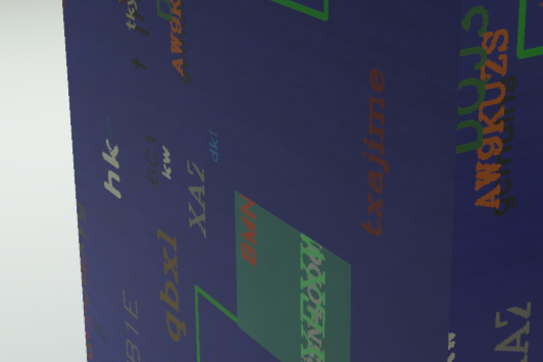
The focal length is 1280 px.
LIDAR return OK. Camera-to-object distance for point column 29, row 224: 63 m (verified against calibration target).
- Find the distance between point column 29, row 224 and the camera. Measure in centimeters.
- That 63 m doesn't fit this picture. I'd estimate 63.2 cm.
